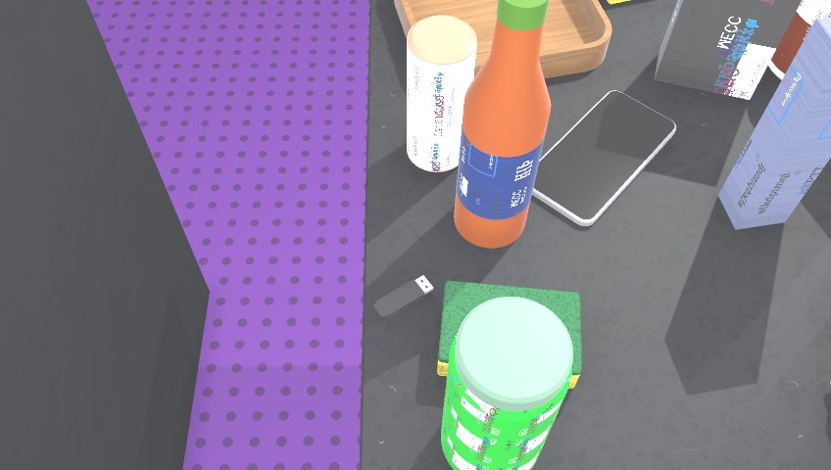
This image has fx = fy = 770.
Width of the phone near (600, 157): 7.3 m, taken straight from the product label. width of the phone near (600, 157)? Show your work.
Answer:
7.3 m can't be right, so I'll go by the picture.
Depth ≈ 67.2 cm
Edge pixels: (571, 129), (630, 182)
Apparent size = √((630 - 571)² + (182 - 129)²) = 79 px
Real size = depth × apparent size / focal length = 67.2 × 79 / 770 = 6.9 cm
